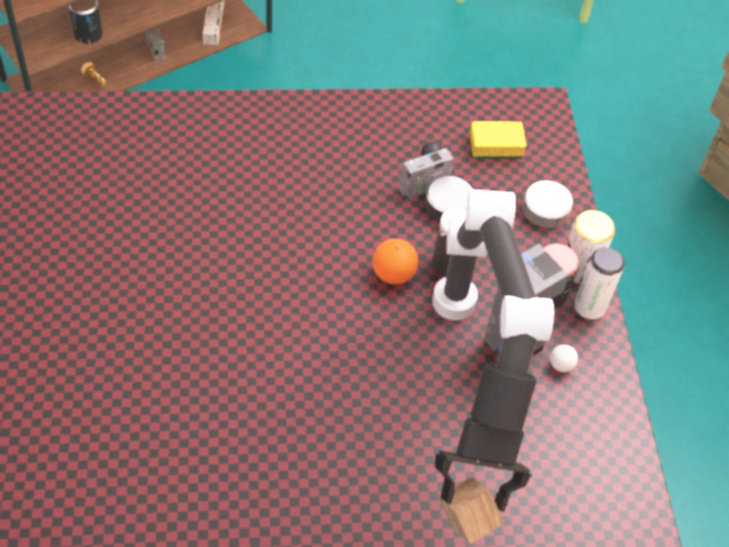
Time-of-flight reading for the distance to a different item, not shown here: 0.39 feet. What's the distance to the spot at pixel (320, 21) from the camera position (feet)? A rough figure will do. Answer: 11
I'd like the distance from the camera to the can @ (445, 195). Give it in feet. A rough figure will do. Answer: 6
